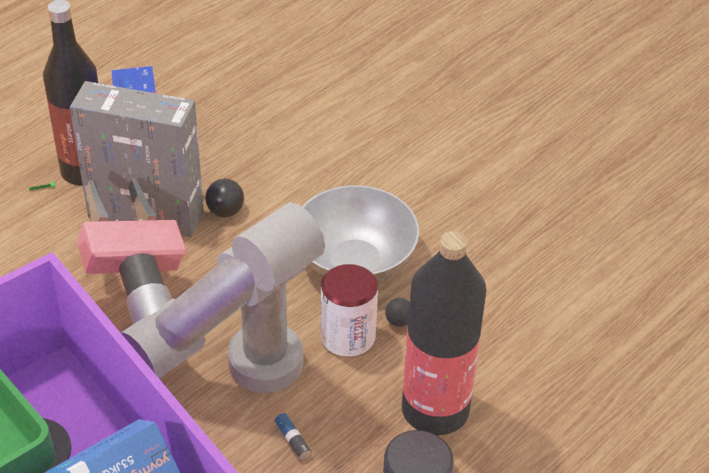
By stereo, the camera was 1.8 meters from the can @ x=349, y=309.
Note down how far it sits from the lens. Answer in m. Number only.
1.8
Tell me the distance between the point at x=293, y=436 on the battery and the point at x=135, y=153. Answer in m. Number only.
0.47
